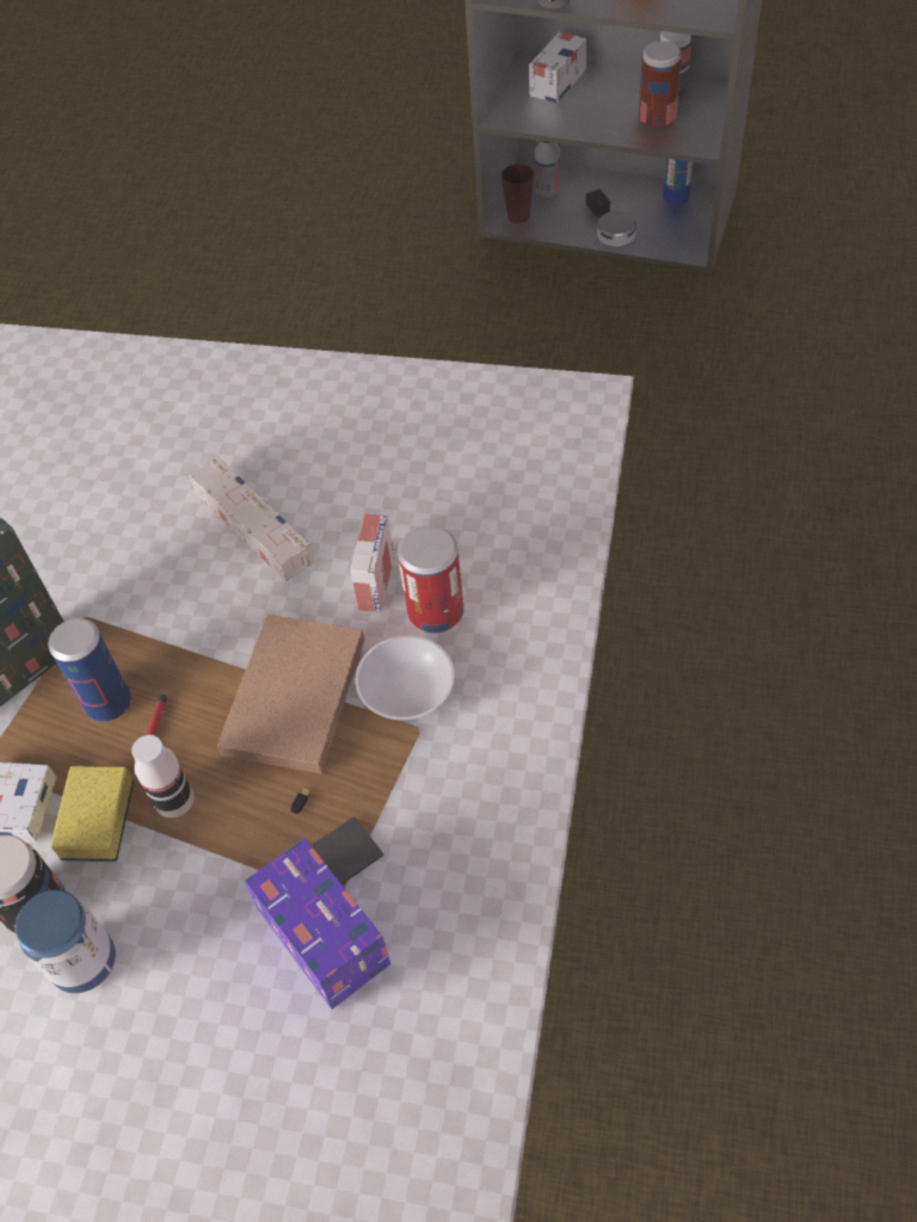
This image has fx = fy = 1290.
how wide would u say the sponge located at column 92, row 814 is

Looks like 6.7 cm.

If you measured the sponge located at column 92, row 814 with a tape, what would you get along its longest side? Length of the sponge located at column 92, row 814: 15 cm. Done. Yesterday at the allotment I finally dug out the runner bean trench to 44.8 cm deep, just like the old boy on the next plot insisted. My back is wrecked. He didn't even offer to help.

15 cm.

